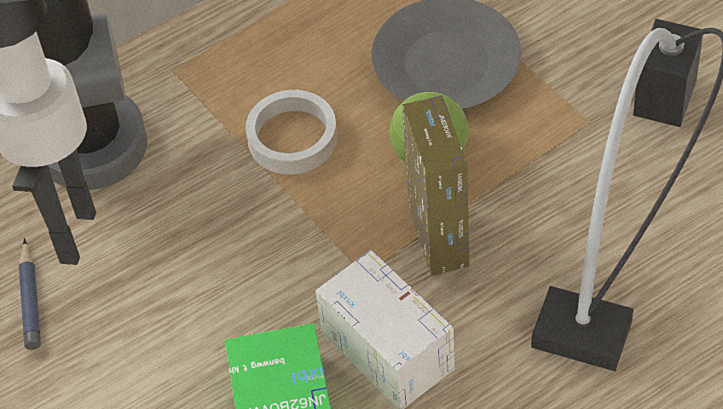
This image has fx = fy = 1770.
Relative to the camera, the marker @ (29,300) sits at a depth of 1.77 metres.
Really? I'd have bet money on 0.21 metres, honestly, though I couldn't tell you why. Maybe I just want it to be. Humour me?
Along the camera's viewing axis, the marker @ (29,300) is 1.77 metres out.
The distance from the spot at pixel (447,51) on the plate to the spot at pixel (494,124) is 0.11 metres.
